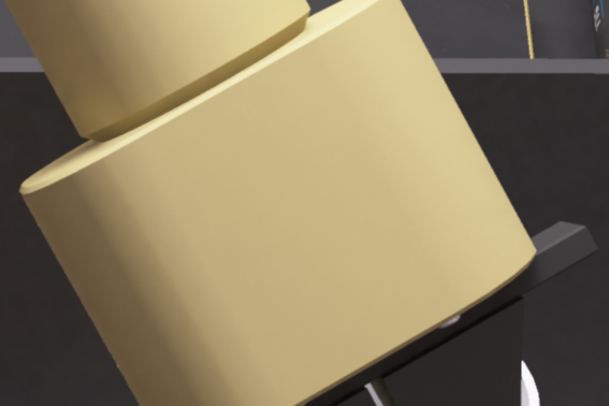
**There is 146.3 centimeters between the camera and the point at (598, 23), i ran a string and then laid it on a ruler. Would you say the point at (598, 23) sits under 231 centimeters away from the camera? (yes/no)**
yes

